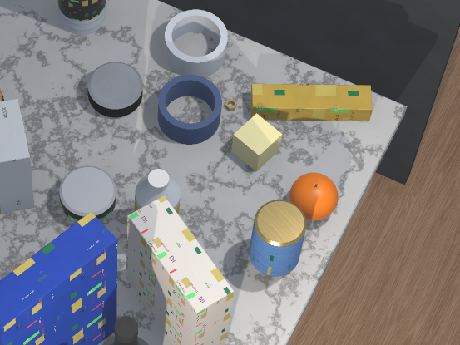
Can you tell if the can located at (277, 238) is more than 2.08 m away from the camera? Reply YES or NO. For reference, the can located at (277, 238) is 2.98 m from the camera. YES
